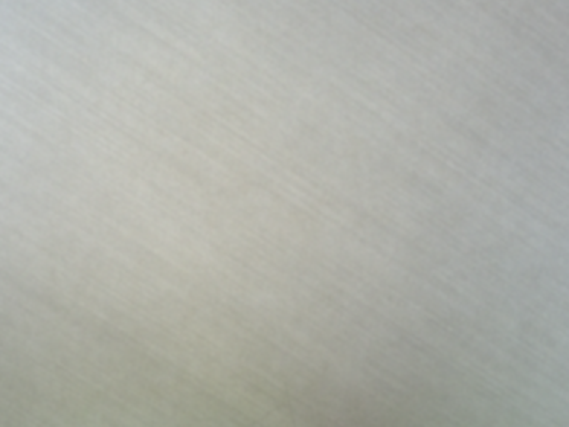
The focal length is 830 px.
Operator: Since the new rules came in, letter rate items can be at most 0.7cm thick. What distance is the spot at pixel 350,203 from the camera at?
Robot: 11.8cm
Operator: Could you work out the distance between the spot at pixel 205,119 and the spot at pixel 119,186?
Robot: 1.6cm
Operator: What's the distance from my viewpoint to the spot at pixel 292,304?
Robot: 12.2cm
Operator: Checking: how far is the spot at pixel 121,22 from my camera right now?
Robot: 11.2cm
